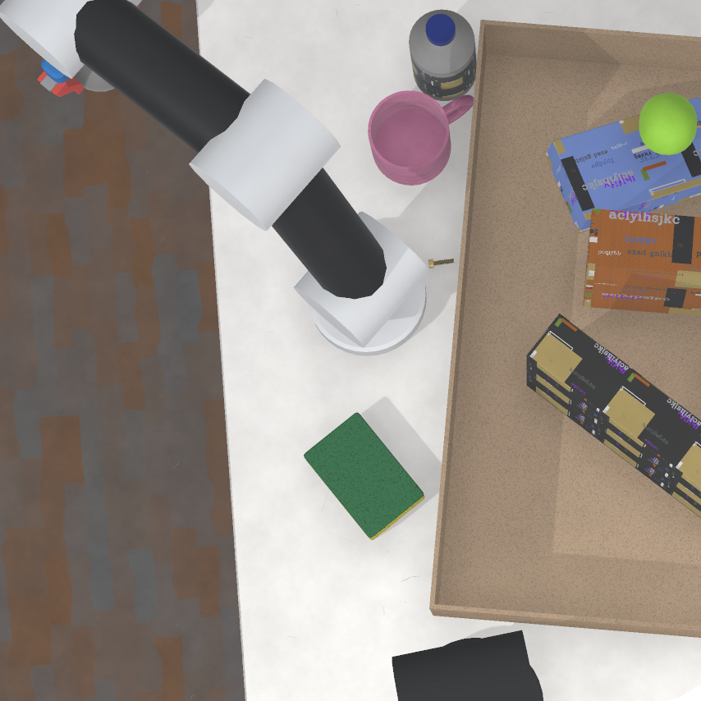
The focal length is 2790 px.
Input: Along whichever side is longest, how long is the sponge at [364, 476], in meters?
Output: 0.11
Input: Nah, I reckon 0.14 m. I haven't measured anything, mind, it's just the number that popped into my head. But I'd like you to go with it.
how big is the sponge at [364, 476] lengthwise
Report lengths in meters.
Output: 0.11
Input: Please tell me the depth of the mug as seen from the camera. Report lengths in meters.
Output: 2.93
